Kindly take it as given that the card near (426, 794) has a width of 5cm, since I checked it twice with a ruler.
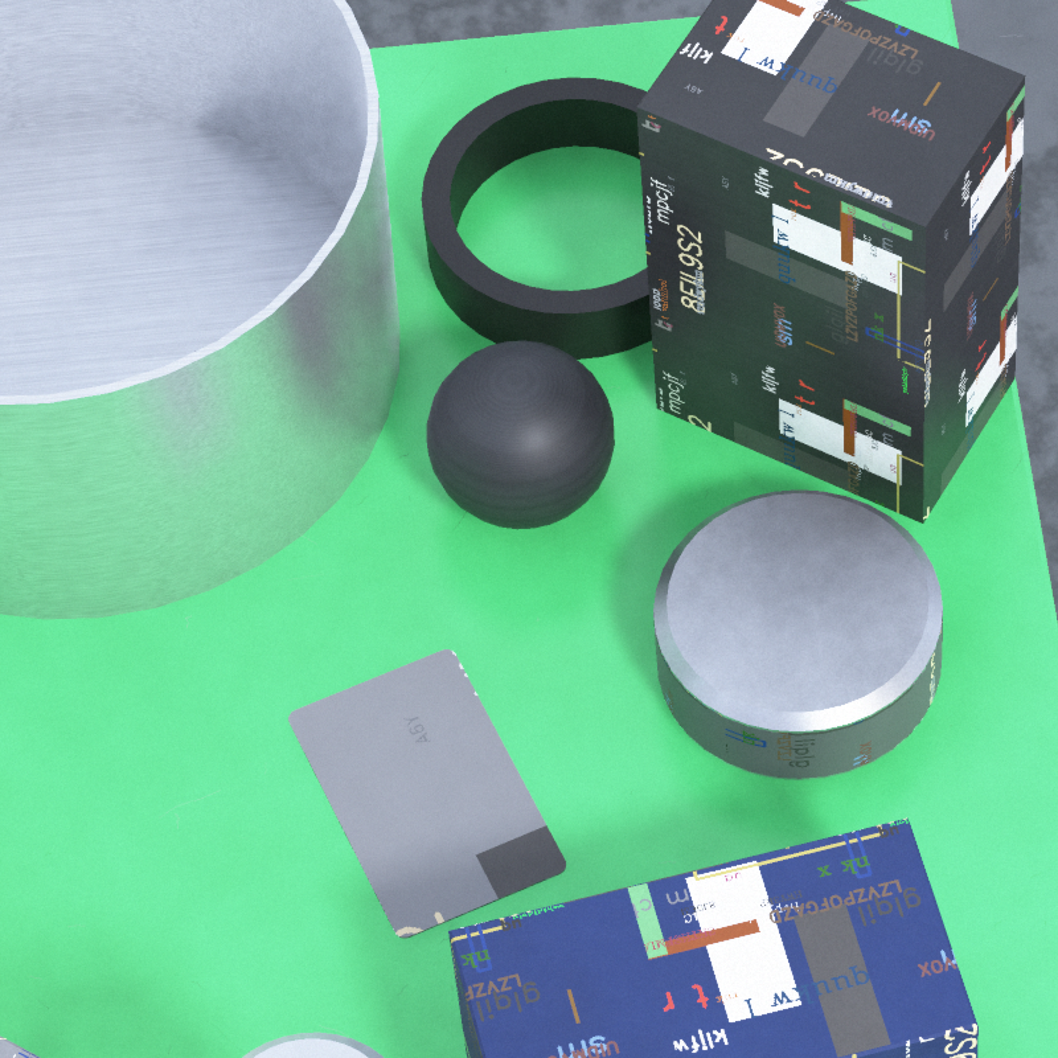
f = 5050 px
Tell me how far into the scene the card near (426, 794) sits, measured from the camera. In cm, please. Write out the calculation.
True span: about 5.0 cm (given)
Edge pixels: (346, 833), (507, 751)
Apparent span = sqrt((507 - 346)^2 + (833 - 751)^2) = 181 px
Distance from the camera = focal length * true span / apparent span = 5050 * 5.0 / 181 = 139.5 cm
